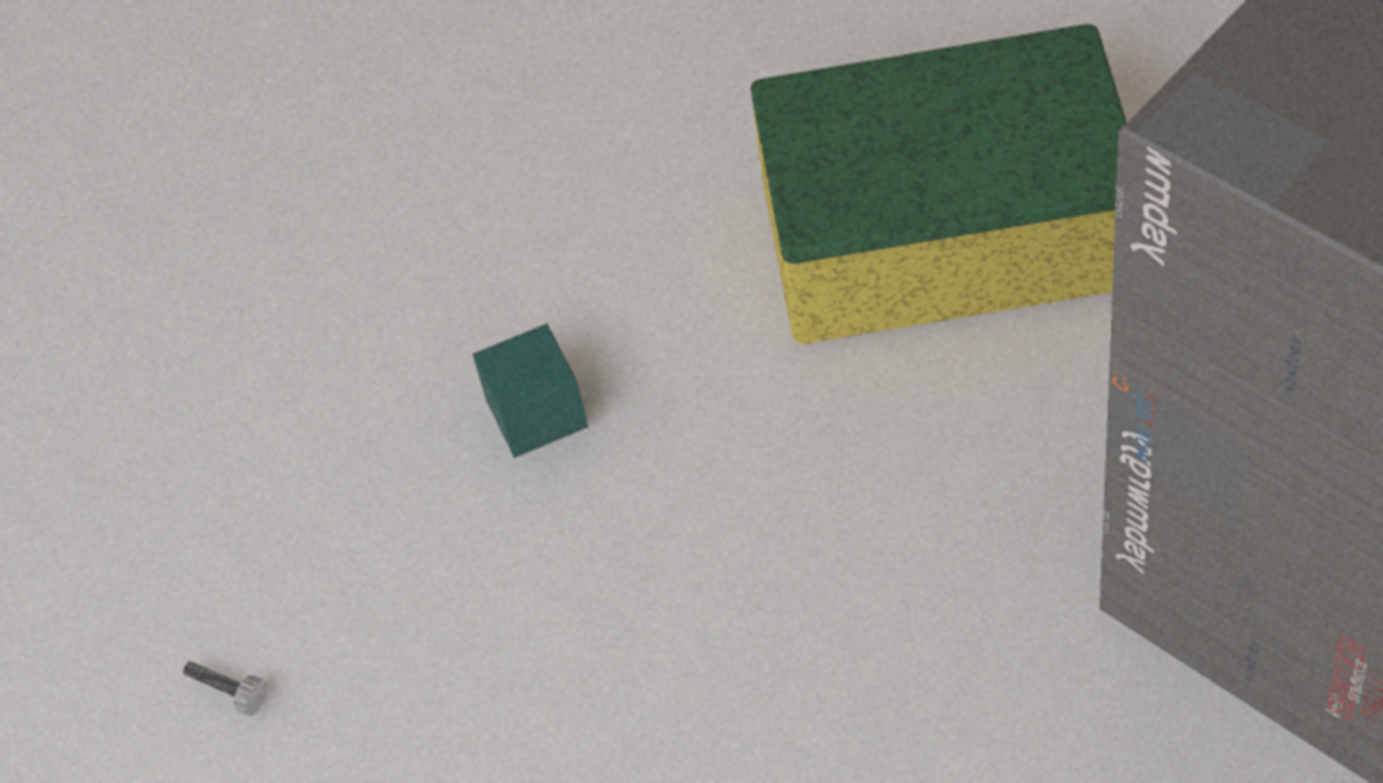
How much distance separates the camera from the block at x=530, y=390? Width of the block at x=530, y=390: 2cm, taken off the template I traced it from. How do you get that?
True span = 2.0 cm (given)
Opposite edges: (490, 407), (573, 372)
Apparent span = √((573 - 490)² + (407 - 372)²) = 90 px
Focal length ≈ 2590 px
Distance = focal length · true span / apparent span = 2590 · 2.0 / 90 = 57.6 cm
